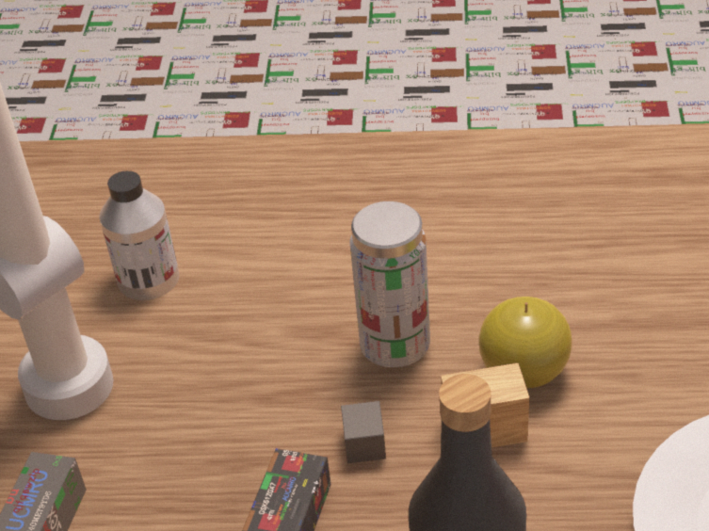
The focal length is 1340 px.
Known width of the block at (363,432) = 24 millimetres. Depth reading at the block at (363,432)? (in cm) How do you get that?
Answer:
Actual size ≈ 2.4 cm (given)
Edge pixels: (344, 434), (382, 430)
Size in the image = sqrt((382 - 344)^2 + (434 - 430)^2) = 38 px
Distance from the camera = focal length * actual size / size in the image = 1340 * 2.4 / 38 = 84.6 cm
